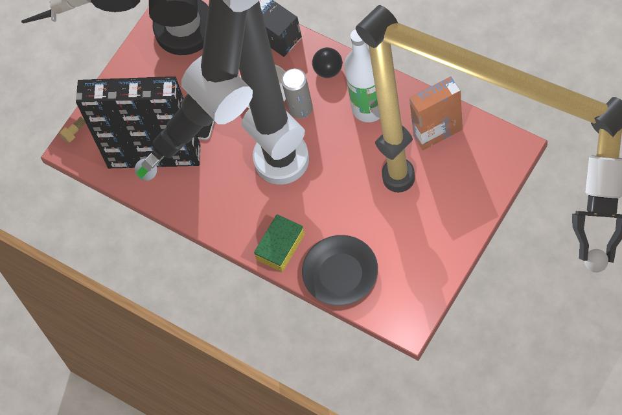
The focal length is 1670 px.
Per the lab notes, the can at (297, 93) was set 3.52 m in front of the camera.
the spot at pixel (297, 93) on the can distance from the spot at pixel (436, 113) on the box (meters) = 0.3
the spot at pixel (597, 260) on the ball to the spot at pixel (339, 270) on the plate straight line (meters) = 0.65
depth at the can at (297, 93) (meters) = 3.52
